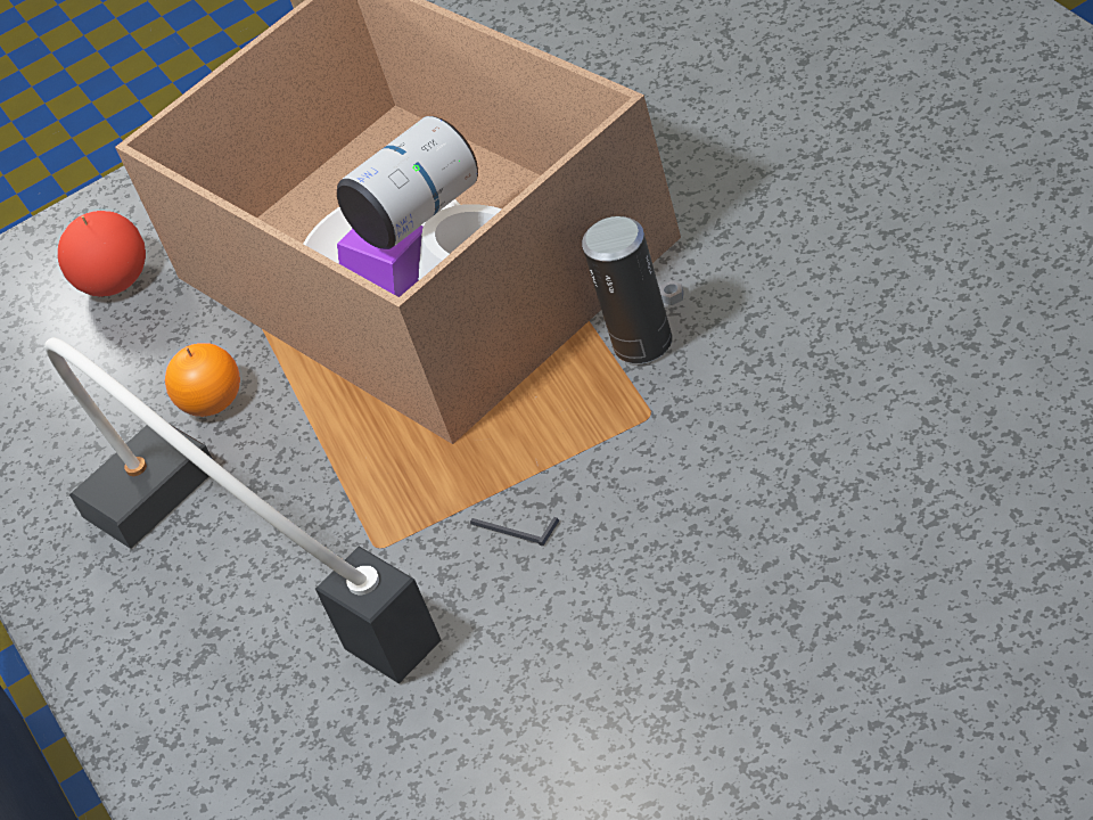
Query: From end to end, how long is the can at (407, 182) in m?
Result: 0.13
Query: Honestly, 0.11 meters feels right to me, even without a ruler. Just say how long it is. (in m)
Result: 0.13
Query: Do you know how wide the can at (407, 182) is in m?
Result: 0.07
